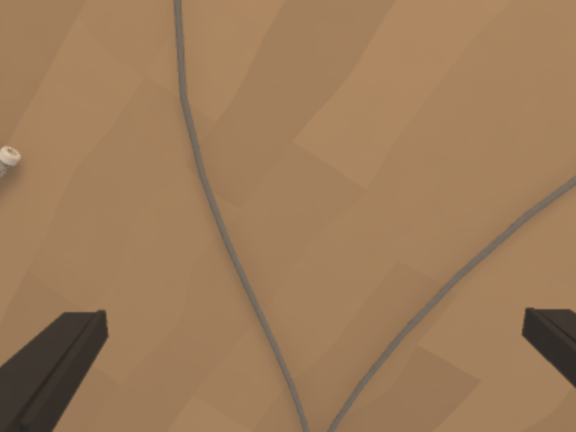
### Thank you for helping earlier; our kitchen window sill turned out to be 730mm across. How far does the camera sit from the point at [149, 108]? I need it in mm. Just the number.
221

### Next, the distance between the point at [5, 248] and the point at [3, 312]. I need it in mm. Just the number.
39

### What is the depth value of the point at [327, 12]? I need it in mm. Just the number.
209

